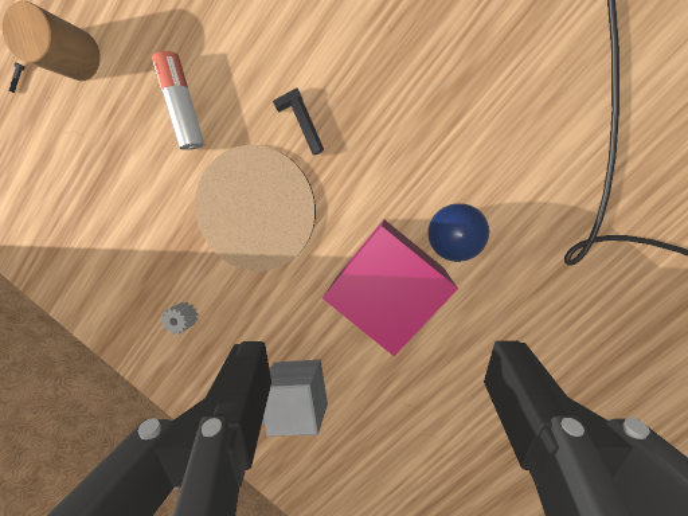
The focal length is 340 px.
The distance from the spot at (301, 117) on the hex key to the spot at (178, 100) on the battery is 3.6 inches.
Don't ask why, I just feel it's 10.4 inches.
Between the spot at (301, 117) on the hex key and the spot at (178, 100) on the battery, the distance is 3.6 inches.
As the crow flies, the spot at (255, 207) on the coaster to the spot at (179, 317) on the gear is 4.4 inches.
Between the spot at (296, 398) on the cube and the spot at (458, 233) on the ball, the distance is 6.4 inches.
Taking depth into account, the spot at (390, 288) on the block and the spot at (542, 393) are 4.7 inches apart.
